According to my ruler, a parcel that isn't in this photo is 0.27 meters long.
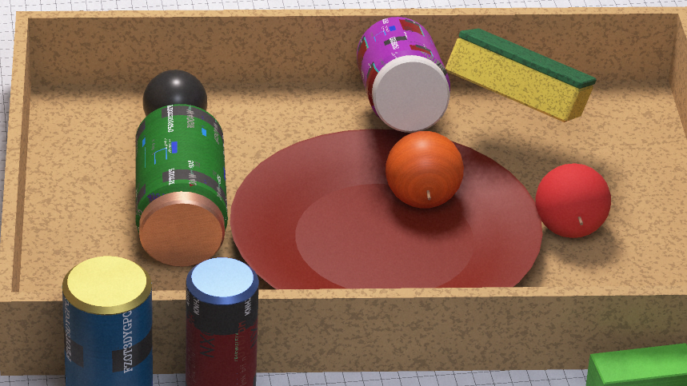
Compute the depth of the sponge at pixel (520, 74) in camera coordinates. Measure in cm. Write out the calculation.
True size ≈ 12.0 cm
Edge pixels: (454, 46), (586, 102)
Size in the image = sqrt((586 - 454)^2 + (102 - 46)^2) = 143 px
Focal length ≈ 2410 px
Distance = focal length * true size / size in the image = 2410 * 12.0 / 143 = 202.2 cm
